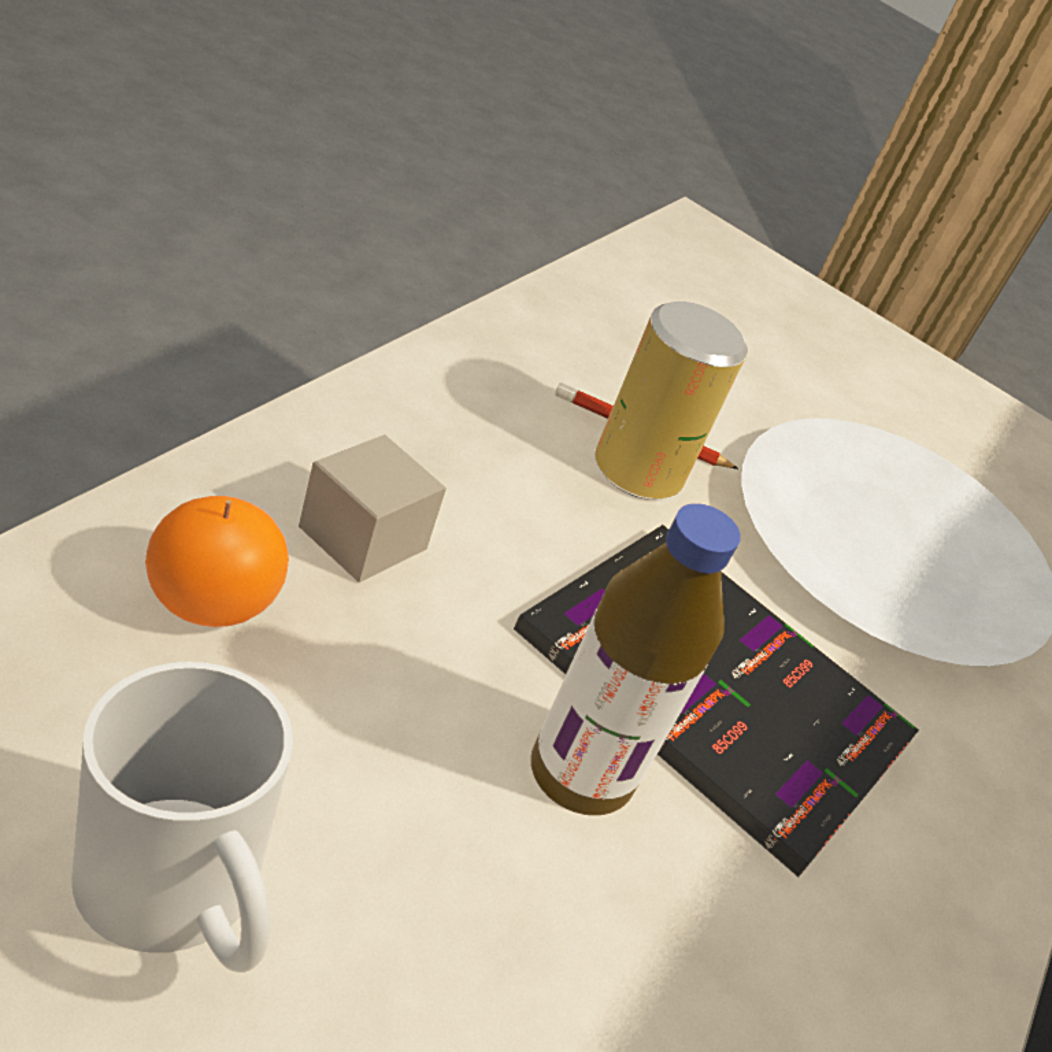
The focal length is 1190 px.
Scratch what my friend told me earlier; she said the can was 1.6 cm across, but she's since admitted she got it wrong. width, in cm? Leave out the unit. 6.3
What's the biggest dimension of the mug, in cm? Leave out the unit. 11.5
